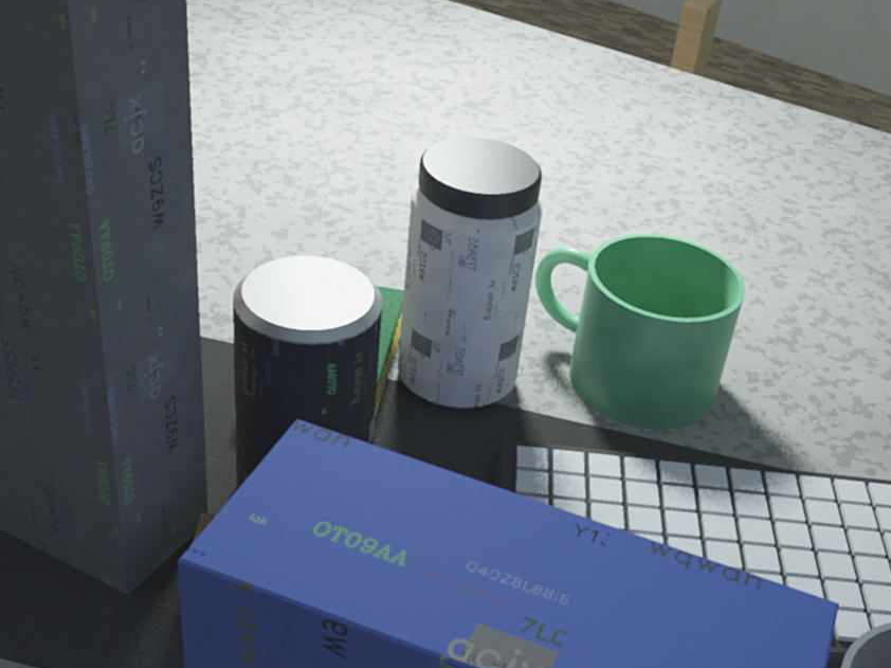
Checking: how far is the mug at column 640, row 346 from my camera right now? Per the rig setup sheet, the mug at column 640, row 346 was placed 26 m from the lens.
Roughly 26.5 in. The 26 m figure must have the wrong number or unit.
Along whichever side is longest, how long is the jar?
about 5.8 in
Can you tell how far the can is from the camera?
about 21.1 in
